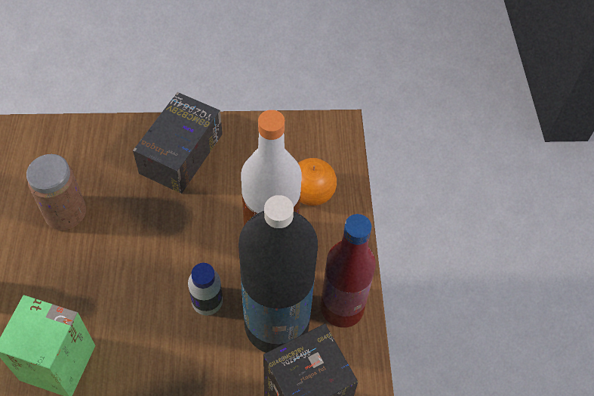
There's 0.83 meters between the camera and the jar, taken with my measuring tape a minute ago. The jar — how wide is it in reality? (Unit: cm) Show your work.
Distance from the camera = 83.0 cm (as stated)
Endpoints: (36, 201), (76, 181)
Size in pixels = sqrt((76 - 36)^2 + (201 - 181)^2) = 45 px
Focal length: about 750 px
Physical size = distance from the camera * size in pixels / focal length = 83.0 * 45 / 750 = 5.0 cm
